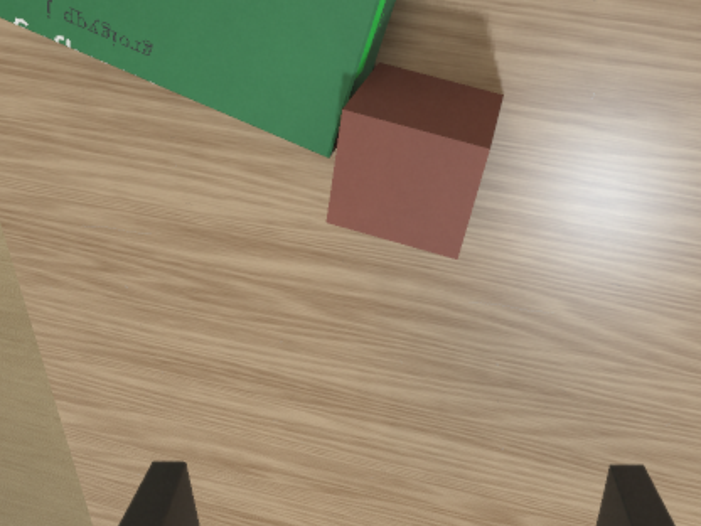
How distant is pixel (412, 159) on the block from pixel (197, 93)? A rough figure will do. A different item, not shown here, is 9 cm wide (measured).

7 cm

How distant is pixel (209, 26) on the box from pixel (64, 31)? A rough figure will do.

5 cm

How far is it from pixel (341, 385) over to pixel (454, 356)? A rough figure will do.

6 cm

